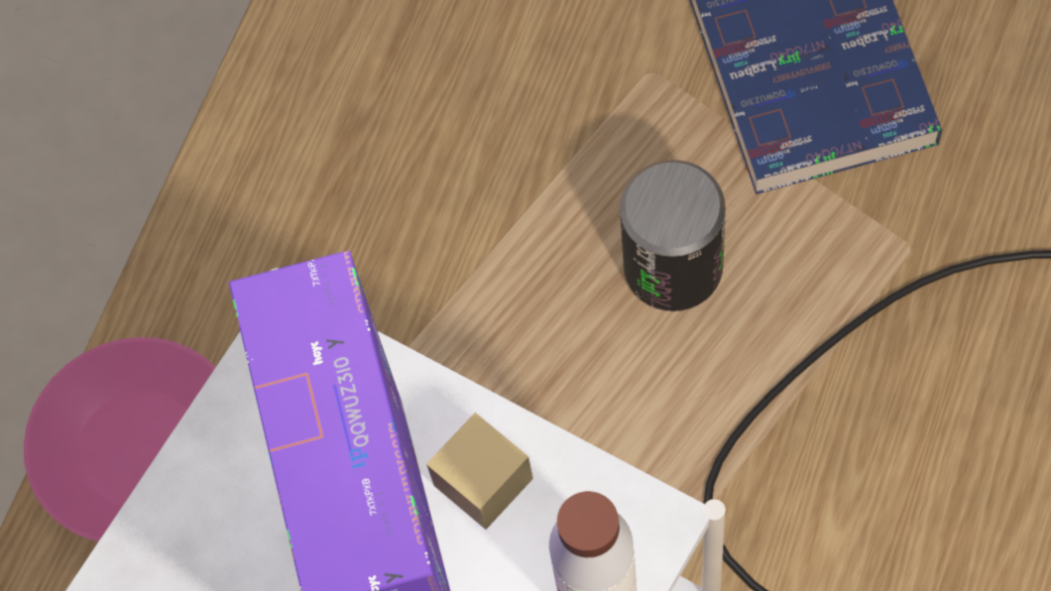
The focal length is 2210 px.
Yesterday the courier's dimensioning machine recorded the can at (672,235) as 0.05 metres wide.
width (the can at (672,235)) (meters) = 0.05
